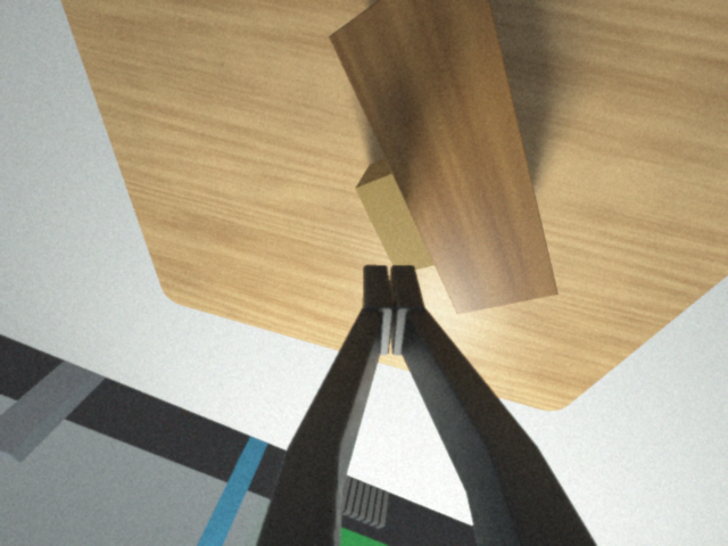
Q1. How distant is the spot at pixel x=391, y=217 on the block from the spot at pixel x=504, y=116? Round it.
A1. 0.07 m.

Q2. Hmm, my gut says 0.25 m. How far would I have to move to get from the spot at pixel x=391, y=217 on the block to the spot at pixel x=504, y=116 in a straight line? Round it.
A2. 0.07 m.

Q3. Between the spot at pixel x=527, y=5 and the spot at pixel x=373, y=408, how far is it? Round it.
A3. 0.33 m.

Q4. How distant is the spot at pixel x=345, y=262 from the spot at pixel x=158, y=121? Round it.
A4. 0.14 m.

